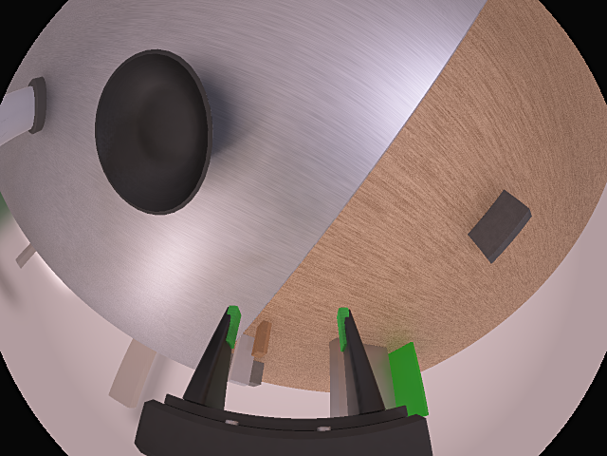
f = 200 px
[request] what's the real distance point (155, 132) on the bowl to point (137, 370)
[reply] 268.2 centimetres
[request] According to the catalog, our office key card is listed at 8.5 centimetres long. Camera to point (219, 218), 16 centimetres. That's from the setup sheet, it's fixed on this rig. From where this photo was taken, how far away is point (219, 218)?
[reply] 16 centimetres
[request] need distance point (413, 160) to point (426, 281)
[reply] 103.6 centimetres
